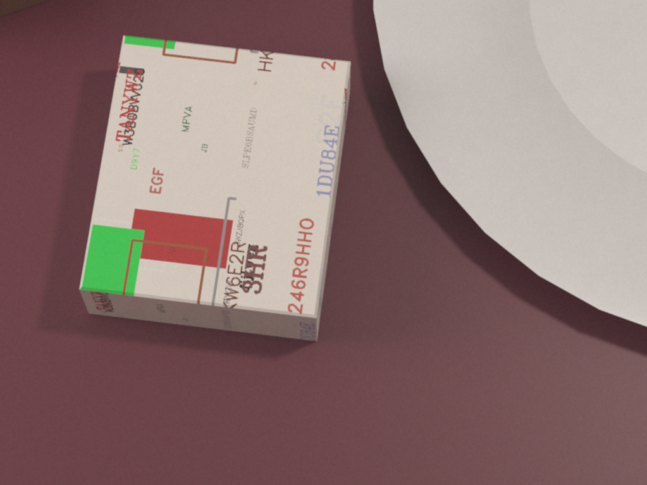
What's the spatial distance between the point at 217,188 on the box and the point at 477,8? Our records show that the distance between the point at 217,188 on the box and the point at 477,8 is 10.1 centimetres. I get 10.1 centimetres.
